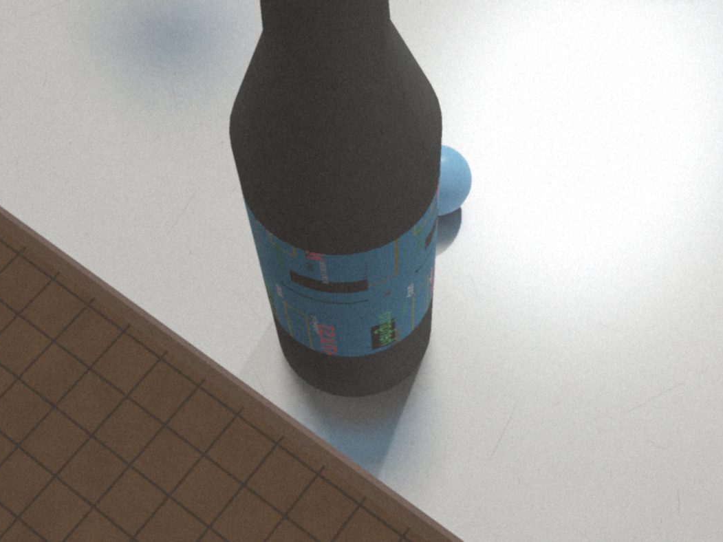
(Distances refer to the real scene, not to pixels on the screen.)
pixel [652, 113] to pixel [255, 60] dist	24 cm.
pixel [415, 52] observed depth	50 cm.
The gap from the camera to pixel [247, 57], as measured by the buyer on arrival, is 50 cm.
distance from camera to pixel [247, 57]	50 cm.
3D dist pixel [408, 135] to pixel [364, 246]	4 cm.
